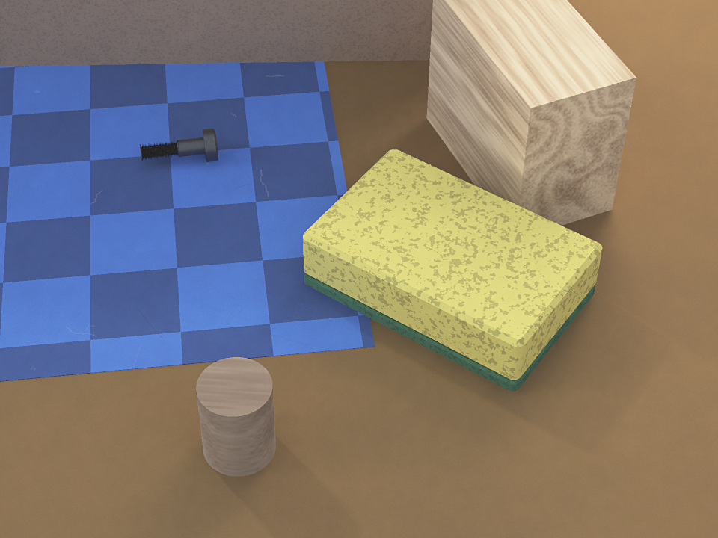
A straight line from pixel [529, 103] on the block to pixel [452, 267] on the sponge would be 73 mm long.
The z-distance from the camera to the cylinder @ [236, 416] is 522 mm.
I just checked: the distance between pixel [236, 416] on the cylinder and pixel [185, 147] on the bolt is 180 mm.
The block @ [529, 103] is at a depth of 587 mm.
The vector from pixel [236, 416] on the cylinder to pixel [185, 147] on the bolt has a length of 180 mm.
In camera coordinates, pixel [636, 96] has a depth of 709 mm.
